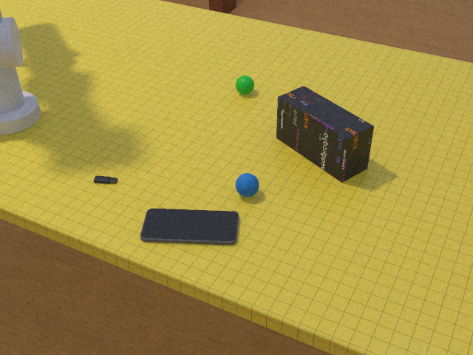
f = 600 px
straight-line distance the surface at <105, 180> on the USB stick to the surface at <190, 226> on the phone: 19.6 cm.
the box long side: 19.1 cm.
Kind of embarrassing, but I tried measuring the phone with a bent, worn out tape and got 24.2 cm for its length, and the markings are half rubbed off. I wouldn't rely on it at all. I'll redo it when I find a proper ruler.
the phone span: 15 cm.
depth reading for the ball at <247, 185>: 97.6 cm.
